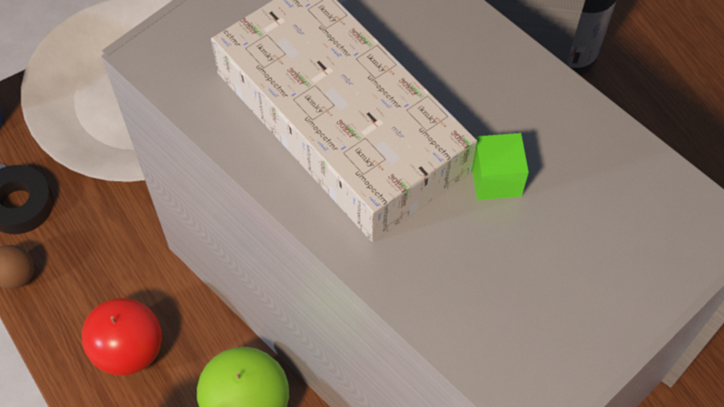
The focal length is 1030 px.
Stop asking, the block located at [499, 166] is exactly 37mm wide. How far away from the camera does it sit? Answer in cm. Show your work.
Real span ~ 3.7 cm (given)
Edge pixels: (472, 168), (526, 164)
Span in the image = sqrt((526 - 472)**2 + (168 - 164)**2) = 54 px
Depth = focal length * real span / span in the image = 1030 * 3.7 / 54 = 70.6 cm
